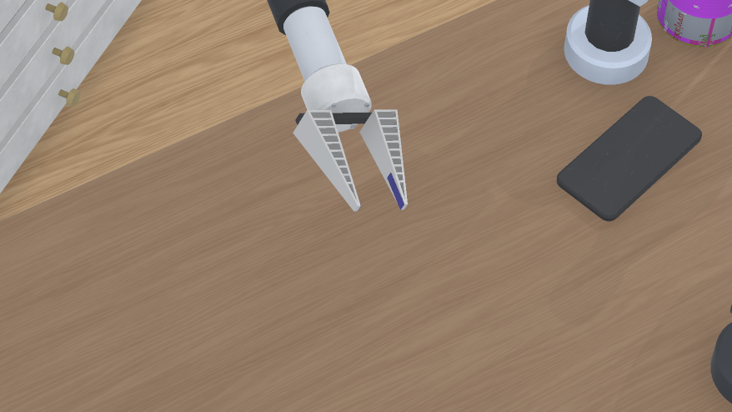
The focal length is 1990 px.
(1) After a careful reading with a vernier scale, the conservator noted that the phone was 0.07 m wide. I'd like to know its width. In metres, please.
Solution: It's 0.07 m, as stated.
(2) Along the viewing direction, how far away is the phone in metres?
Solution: The depth is 1.88 m.
